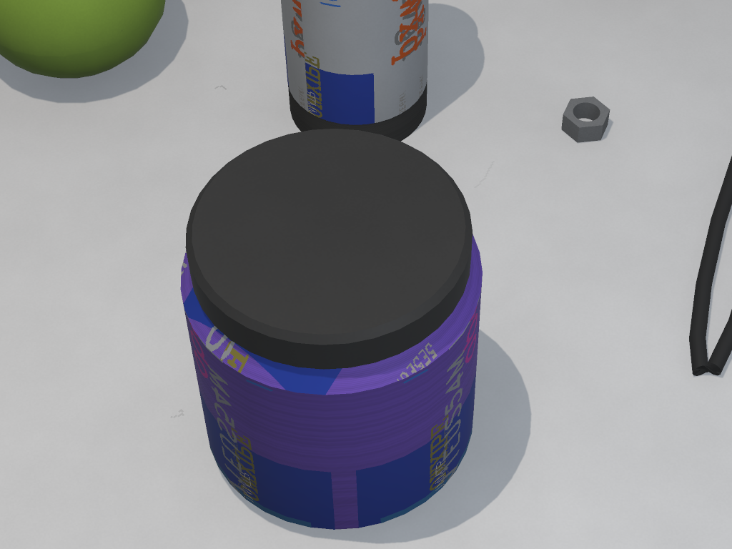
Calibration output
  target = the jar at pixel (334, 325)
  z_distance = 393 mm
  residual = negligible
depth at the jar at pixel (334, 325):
393 mm
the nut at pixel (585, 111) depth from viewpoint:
578 mm
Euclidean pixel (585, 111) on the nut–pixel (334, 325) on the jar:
222 mm
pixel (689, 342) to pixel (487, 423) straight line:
77 mm
